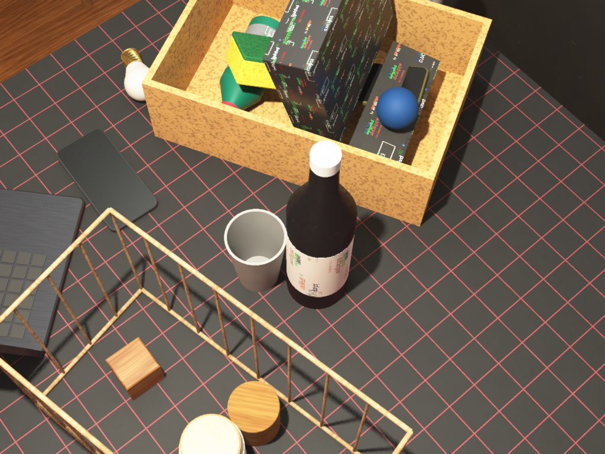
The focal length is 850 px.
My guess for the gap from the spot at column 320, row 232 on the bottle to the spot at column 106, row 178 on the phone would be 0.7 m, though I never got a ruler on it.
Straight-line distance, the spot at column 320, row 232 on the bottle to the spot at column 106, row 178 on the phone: 0.378 m.
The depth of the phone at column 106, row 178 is 1.125 m.
